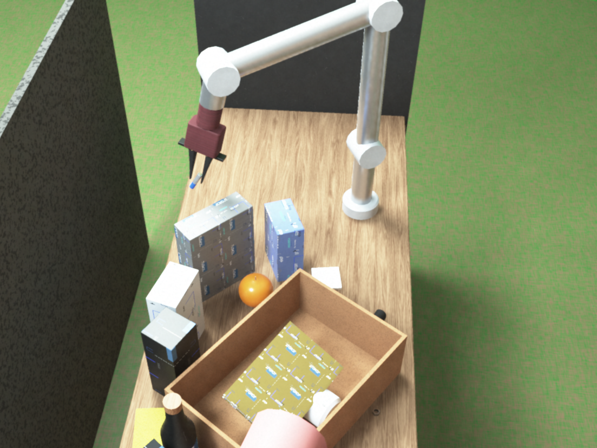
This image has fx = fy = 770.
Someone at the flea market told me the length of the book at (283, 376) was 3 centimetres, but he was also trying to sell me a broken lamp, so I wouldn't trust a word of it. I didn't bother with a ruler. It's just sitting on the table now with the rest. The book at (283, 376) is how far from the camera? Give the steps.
Physical size ≈ 19.5 cm
Edge pixels: (249, 421), (317, 345)
Size in pixels = √((317 - 249)² + (421 - 345)²) = 102 px
Depth = focal length × physical size / size in pixels = 770 × 19.5 / 102 = 147.2 cm
